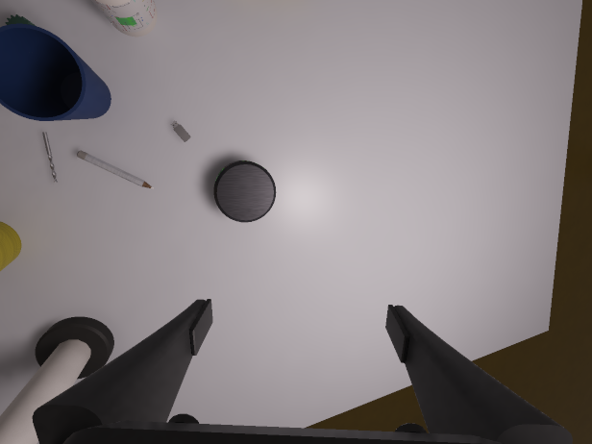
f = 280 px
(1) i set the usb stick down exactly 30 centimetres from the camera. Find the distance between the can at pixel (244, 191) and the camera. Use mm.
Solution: The can at pixel (244, 191) is at a depth of 384 mm.
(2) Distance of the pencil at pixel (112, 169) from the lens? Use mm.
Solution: Relative to the camera, the pencil at pixel (112, 169) sits at a depth of 359 mm.
